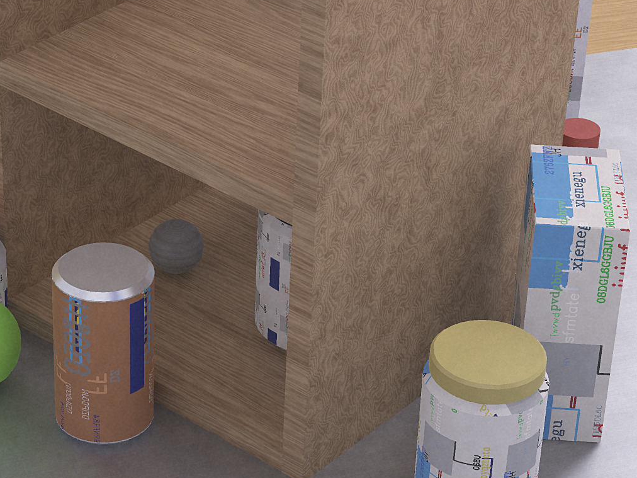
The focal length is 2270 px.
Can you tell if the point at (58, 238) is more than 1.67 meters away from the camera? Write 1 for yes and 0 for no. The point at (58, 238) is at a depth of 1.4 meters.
0
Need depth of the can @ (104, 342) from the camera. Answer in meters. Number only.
1.25
